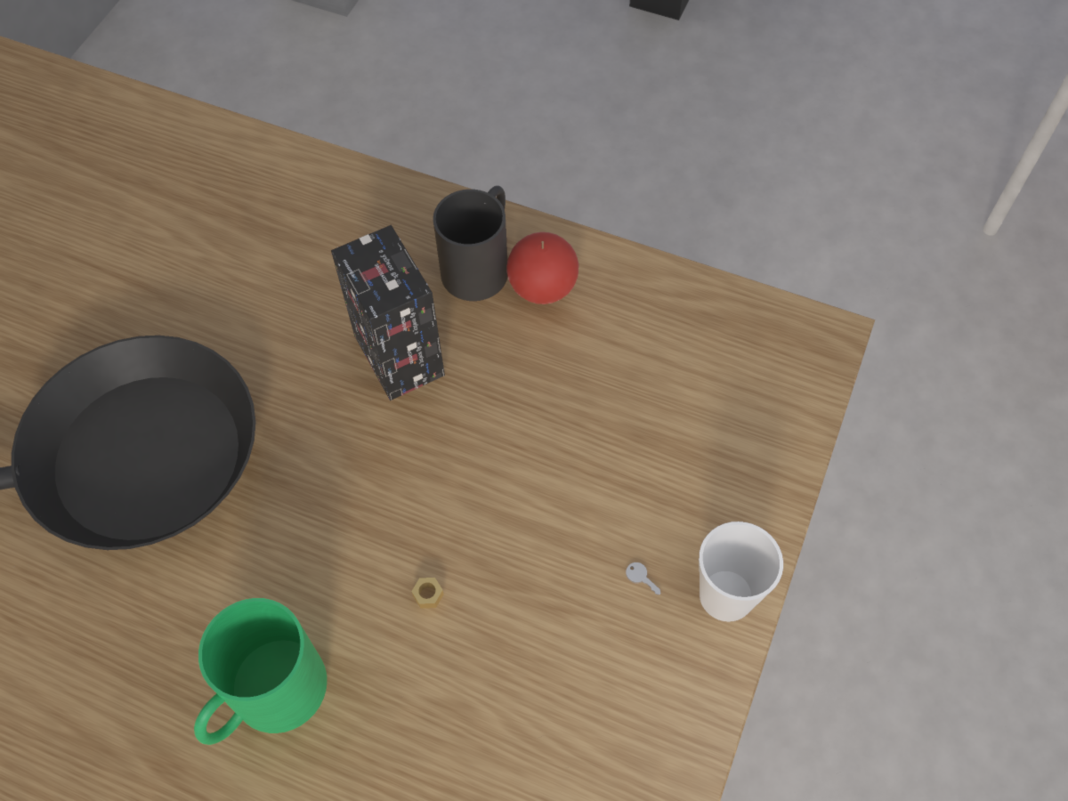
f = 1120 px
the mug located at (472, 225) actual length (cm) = 12
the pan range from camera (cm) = 115.6
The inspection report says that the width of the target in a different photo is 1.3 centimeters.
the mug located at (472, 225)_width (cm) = 7.4
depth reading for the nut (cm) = 107.4
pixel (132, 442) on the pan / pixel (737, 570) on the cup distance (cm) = 62.6
